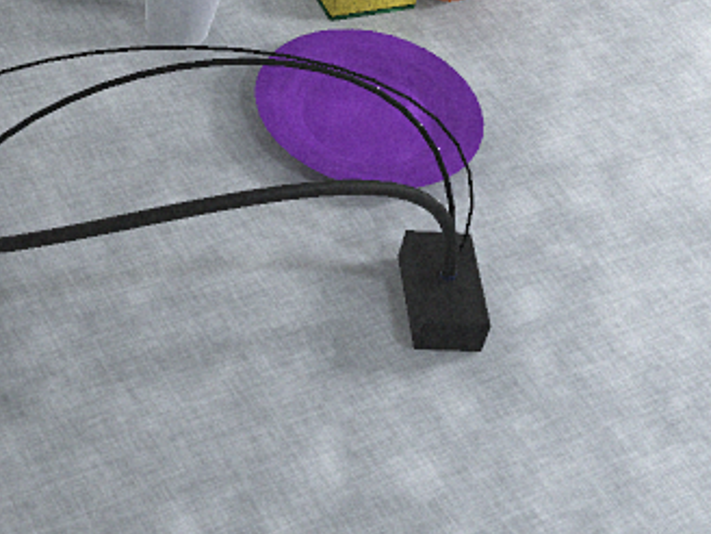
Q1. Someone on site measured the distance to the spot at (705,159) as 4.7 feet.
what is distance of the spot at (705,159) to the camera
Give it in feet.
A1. 4.7 feet

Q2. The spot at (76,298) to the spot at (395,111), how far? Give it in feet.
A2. 1.1 feet

